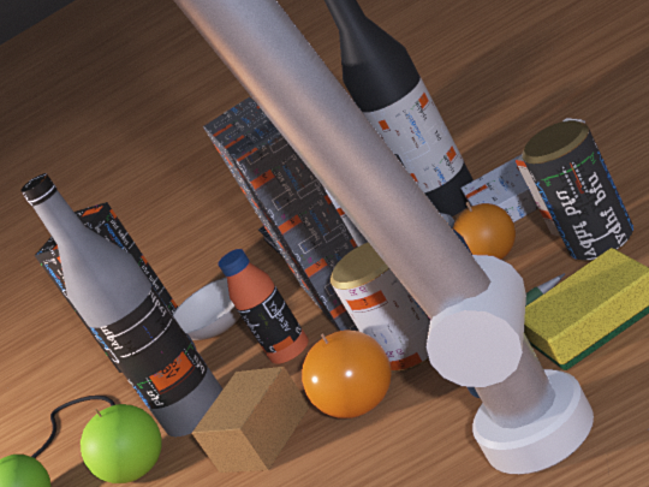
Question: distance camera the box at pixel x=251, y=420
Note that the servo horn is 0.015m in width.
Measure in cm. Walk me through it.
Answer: Actual span ≈ 11.3 cm
Endpoints: (217, 468), (286, 373)
Apparent span = √((286 - 217)² + (468 - 373)²) = 117 px
Focal length ≈ 1330 px
Distance from the camera = focal length × actual span / apparent span = 1330 × 11.3 / 117 = 128.5 cm
